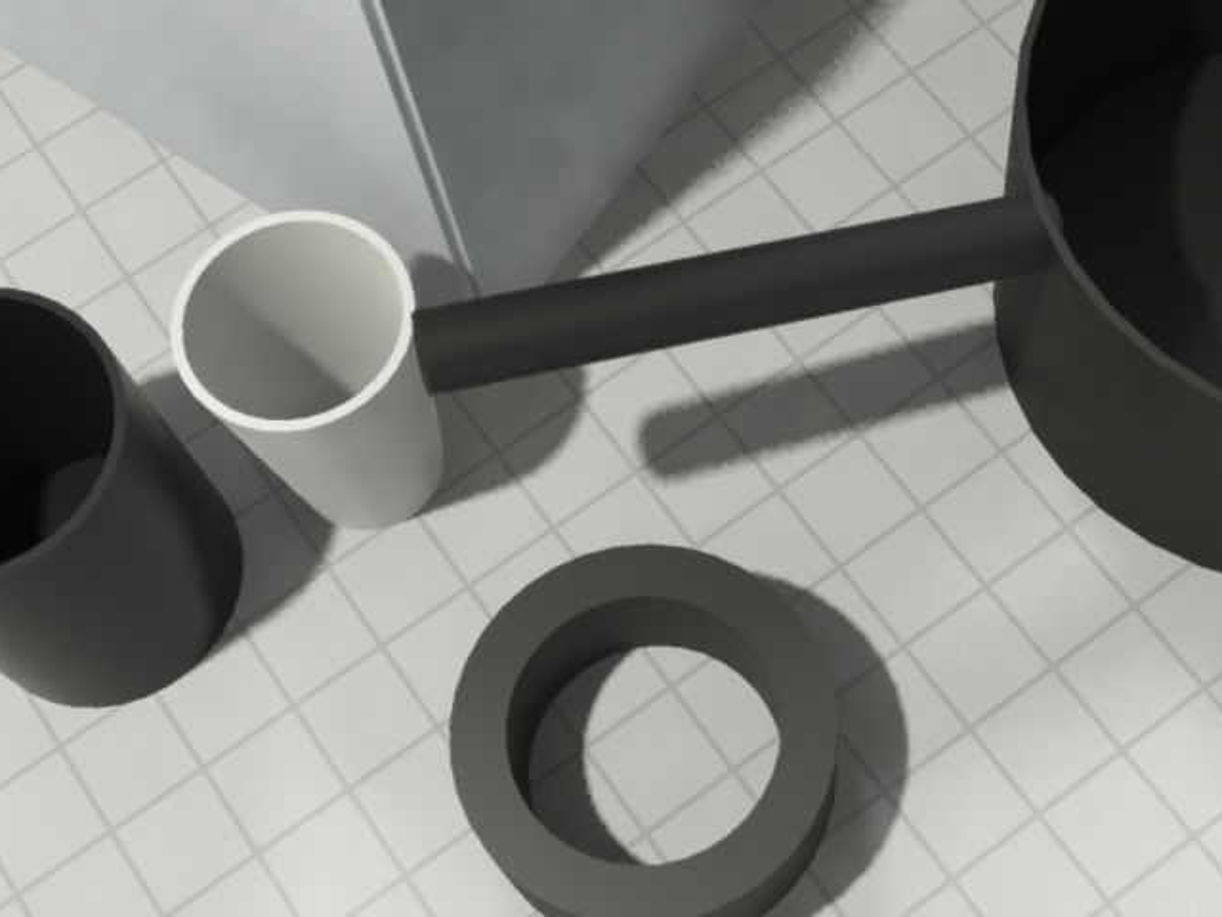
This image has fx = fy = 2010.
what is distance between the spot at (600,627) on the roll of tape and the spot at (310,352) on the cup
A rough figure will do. roughly 0.12 metres
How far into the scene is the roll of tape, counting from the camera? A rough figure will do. roughly 0.59 metres
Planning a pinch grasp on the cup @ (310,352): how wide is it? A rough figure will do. roughly 0.06 metres
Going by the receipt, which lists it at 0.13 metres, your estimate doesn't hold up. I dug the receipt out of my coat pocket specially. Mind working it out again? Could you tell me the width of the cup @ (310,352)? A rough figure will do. 0.13 metres
